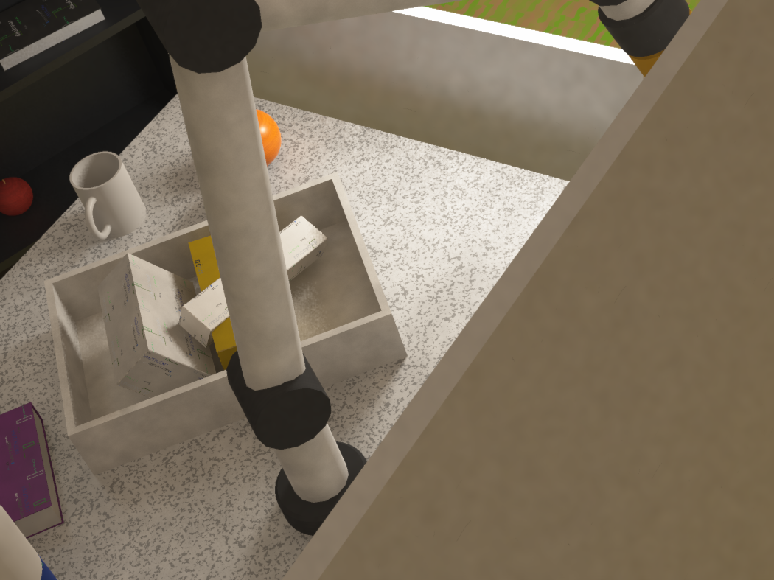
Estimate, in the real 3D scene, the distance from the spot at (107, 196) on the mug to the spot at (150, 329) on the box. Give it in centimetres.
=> 30 cm
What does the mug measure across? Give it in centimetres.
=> 7 cm
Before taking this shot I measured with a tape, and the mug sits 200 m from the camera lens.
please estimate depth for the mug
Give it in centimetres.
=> I think there's been a mix-up: it looks like 197 cm, not 200 m.
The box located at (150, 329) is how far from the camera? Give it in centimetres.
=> 174 cm
